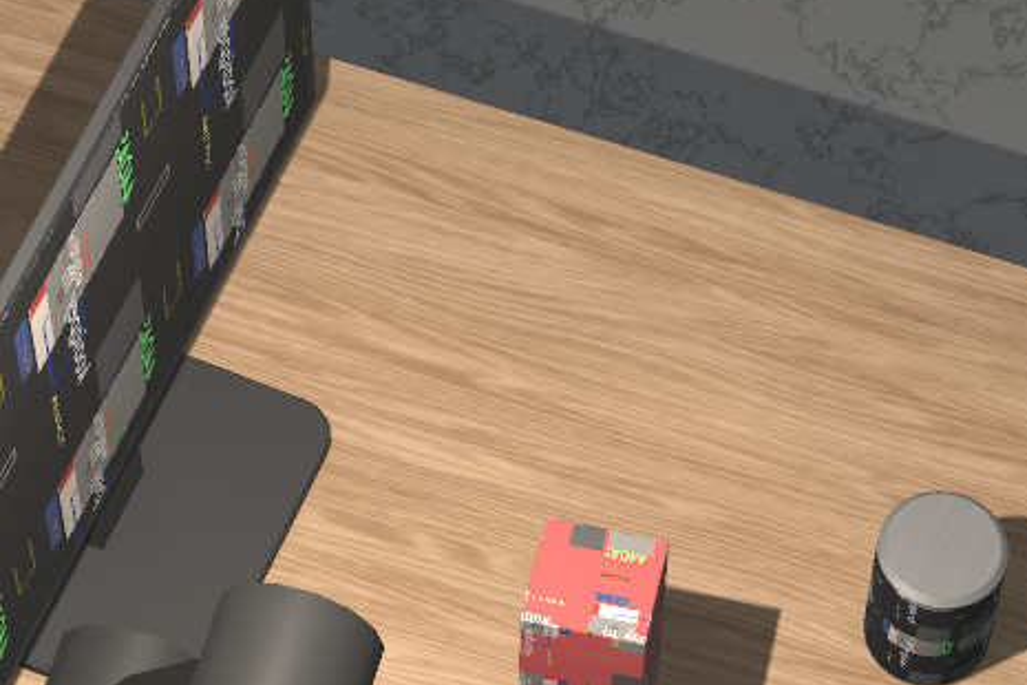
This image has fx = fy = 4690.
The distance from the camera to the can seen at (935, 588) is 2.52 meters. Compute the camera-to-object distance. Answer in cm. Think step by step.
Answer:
Distance from the camera: about 252.0 cm, as given
There's nothing to calculate: the depth is 252.0 cm.
